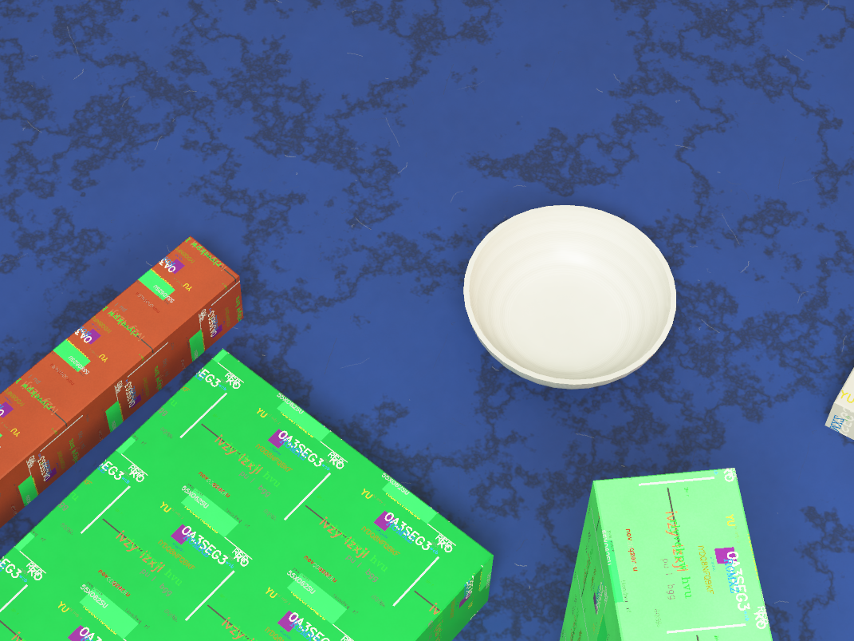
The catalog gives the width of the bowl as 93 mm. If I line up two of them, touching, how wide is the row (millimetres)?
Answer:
186 mm
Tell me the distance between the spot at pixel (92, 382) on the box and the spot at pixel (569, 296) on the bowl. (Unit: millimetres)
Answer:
220 mm
